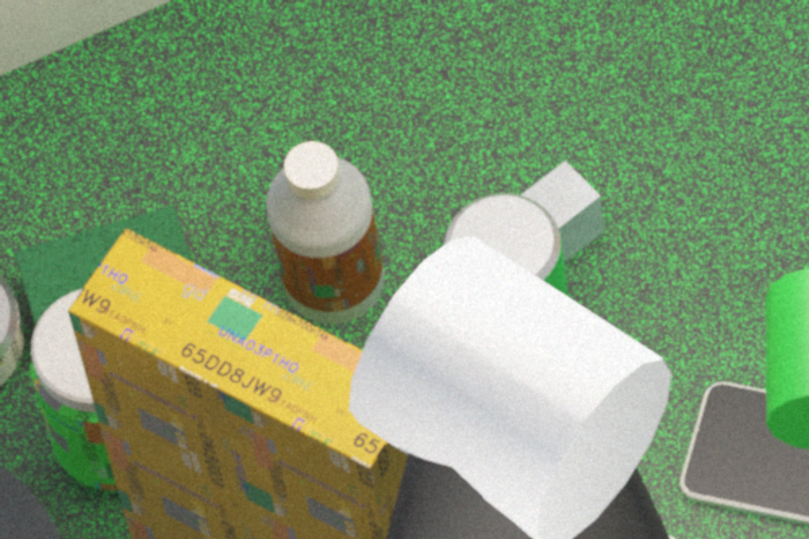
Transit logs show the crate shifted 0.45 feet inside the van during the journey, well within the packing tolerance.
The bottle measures 0.2 feet across.
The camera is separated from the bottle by 12.7 feet.
